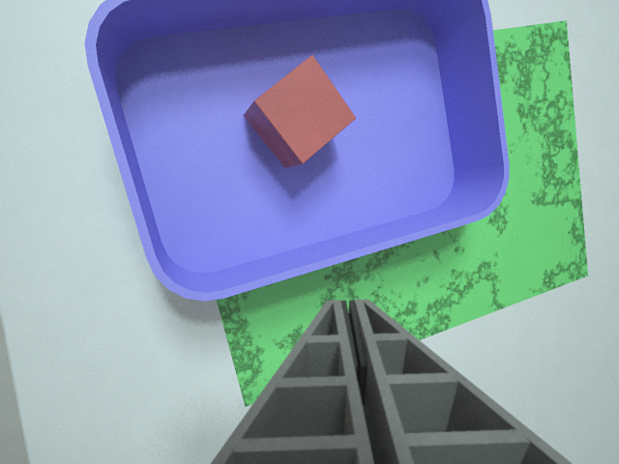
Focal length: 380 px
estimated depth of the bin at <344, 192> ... 31 centimeters.
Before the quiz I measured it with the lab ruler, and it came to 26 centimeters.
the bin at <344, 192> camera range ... 26 centimeters.
